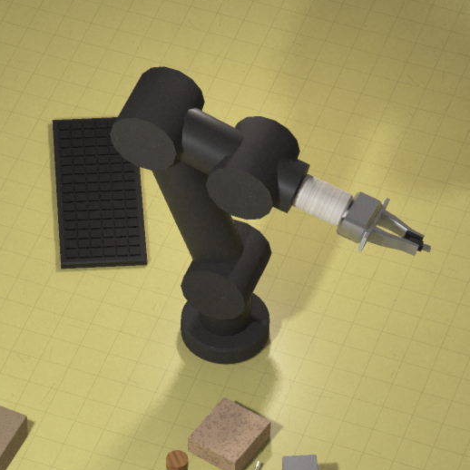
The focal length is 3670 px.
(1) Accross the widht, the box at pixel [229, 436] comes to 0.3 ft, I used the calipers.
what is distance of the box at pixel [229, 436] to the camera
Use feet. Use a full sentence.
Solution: The depth at the box at pixel [229, 436] is 17.7 ft.
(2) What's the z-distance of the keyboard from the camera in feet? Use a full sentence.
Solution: The z-distance from the camera to the keyboard is 18.8 ft.
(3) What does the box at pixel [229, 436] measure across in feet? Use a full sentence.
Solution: The width of the box at pixel [229, 436] is 0.3 ft.
